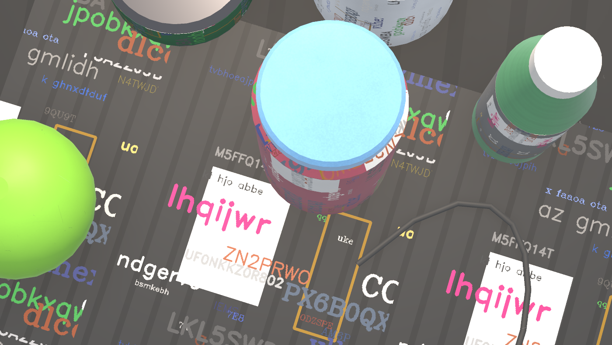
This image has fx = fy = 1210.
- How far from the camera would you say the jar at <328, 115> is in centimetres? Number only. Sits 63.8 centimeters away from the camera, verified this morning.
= 63.8
